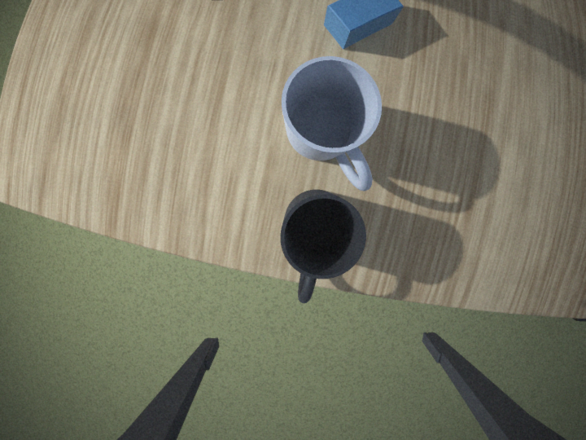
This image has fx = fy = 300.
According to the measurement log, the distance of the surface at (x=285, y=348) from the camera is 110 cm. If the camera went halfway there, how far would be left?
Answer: 55 cm.
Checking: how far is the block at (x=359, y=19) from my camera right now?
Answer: 22.9 cm.
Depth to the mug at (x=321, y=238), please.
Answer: 29.8 cm.
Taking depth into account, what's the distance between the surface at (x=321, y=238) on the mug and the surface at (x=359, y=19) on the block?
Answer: 21.5 cm.
